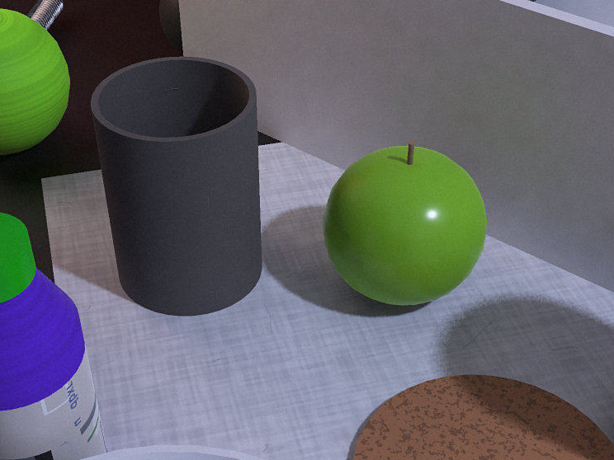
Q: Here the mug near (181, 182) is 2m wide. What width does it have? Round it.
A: I think there's been a mix-up: it looks like 0.07m, not 2m.
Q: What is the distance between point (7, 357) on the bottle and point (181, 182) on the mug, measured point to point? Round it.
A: 0.12m
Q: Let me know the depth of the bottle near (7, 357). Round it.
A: 0.3m
